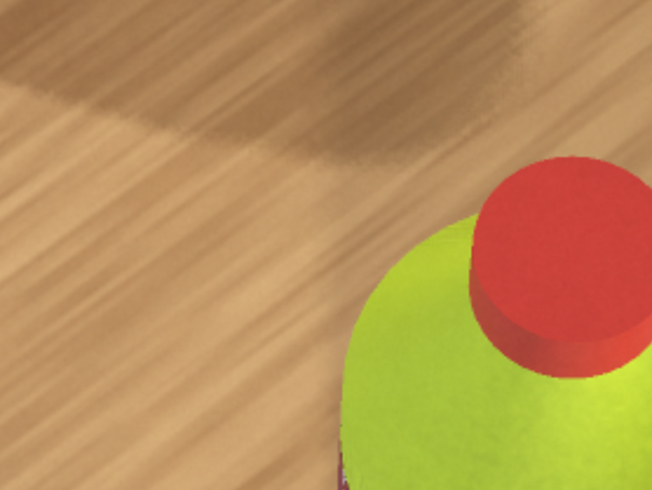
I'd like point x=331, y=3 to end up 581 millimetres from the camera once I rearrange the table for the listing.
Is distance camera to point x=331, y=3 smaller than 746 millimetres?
No
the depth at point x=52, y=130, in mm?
878
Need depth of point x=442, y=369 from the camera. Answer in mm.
702
